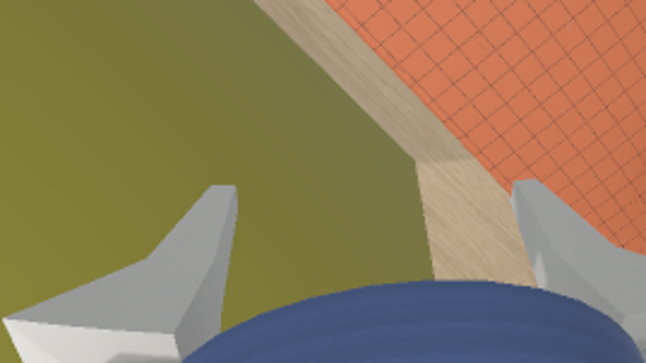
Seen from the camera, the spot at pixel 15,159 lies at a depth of 51.2 centimetres.
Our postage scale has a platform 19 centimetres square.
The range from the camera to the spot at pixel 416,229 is 119.4 centimetres.
